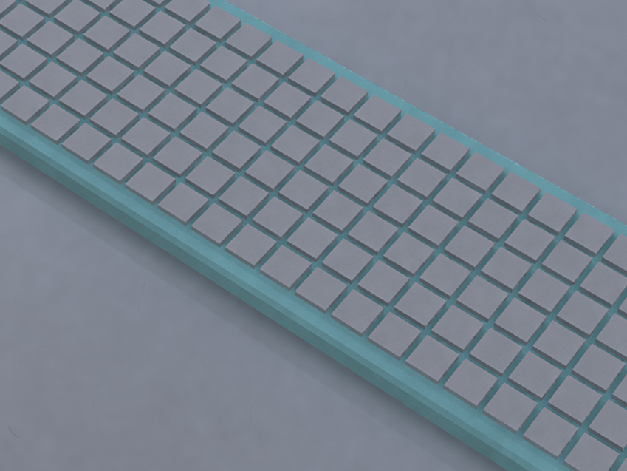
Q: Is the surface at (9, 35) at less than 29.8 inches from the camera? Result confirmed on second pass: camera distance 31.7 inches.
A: No.
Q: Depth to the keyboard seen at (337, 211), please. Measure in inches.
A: 29.1 inches.
